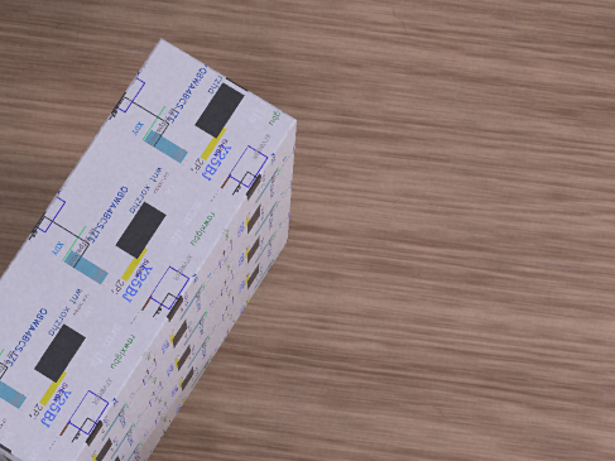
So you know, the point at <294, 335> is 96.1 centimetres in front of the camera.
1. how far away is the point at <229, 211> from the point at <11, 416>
10.6 centimetres
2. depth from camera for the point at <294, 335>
96.1 centimetres
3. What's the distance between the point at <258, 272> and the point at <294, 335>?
4.3 centimetres
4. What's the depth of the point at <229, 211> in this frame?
77 centimetres
